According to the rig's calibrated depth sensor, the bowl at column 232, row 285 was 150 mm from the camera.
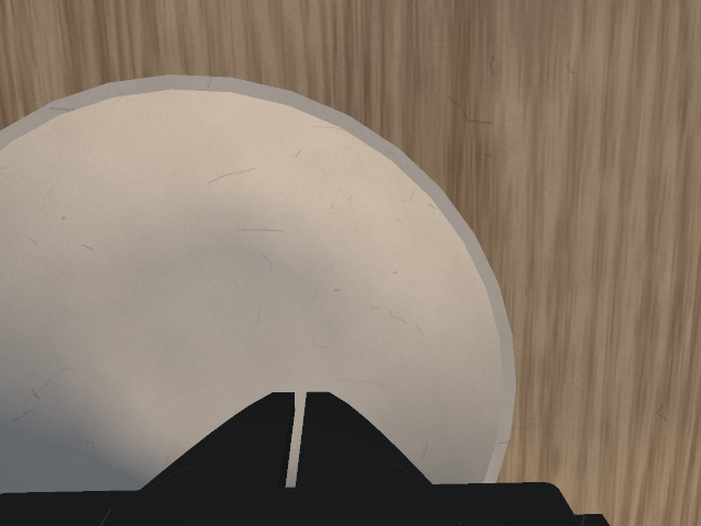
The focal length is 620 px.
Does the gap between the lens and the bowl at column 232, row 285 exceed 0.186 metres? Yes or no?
No.
